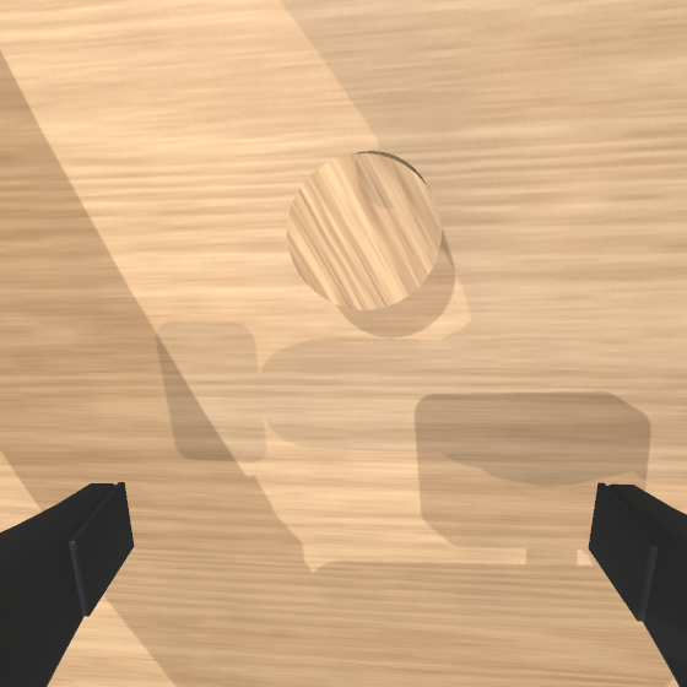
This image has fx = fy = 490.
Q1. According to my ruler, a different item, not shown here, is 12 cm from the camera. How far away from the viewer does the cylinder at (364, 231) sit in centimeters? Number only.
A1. 11.8

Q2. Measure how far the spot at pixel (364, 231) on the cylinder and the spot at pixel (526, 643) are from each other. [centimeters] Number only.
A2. 18.6

